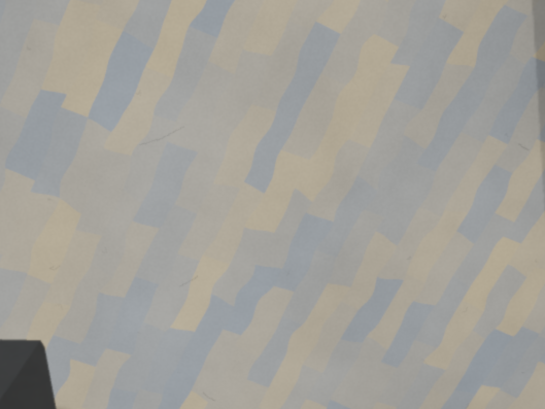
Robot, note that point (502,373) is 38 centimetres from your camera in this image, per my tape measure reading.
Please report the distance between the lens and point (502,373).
38 centimetres

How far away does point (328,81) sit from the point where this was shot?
31.4 centimetres

